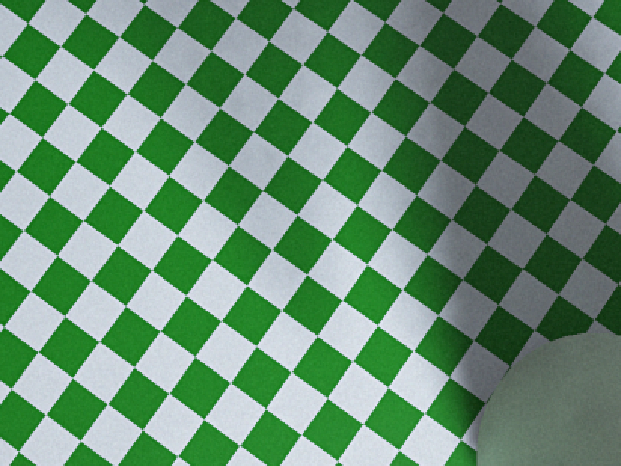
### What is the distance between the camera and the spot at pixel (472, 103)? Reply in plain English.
Close to 7.7 inches.

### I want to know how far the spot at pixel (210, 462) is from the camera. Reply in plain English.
I'd say 7.7 inches.

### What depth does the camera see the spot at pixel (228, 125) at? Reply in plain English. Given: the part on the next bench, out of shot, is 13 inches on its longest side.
Around 7.9 inches.

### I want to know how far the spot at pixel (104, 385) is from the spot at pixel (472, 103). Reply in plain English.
I get 6.1 inches.

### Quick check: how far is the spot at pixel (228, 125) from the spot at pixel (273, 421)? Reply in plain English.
I get 3.9 inches.

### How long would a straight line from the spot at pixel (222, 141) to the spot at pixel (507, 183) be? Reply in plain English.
I get 3.8 inches.

